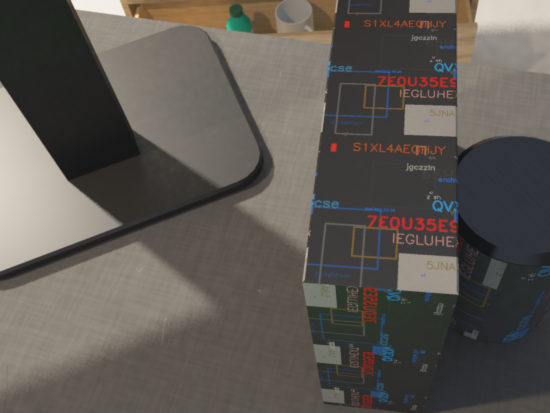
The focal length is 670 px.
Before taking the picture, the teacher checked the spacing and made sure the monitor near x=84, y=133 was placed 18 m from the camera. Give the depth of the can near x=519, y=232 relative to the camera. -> I'd estimate 12.1 inches.
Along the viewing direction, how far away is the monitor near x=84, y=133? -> Roughly 17.6 inches. The 18 m figure must have the wrong number or unit.
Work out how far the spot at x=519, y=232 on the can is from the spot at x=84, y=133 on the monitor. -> roughly 11.2 inches
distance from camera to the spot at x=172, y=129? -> The depth is 19.4 inches.
